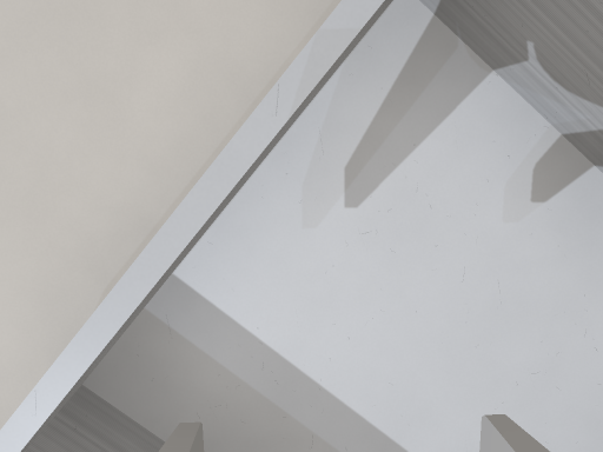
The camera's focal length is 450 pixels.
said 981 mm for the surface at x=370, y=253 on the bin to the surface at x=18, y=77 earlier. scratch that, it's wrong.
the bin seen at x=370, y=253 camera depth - 167 mm
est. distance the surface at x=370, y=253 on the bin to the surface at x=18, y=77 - 138 mm
